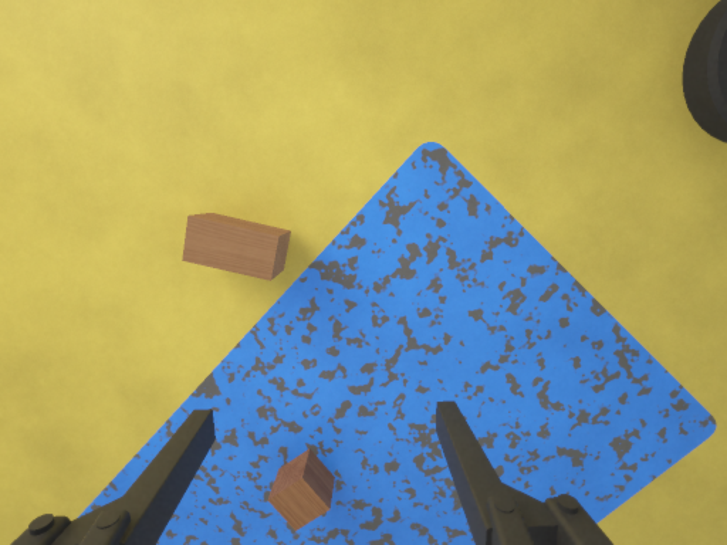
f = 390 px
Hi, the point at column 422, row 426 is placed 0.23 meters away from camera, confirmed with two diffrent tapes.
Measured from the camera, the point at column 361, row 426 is 0.23 meters away.
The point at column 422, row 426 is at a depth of 0.23 meters.
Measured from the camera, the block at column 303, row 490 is 0.21 meters away.
